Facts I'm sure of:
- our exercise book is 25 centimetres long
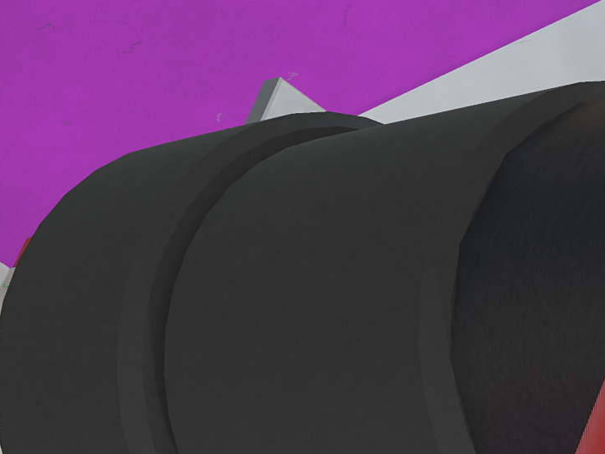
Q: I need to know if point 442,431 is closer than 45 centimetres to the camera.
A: Yes.
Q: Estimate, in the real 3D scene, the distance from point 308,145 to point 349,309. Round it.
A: 5 centimetres.
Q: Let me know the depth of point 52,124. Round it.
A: 87 centimetres.
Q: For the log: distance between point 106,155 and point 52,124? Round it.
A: 2 centimetres.
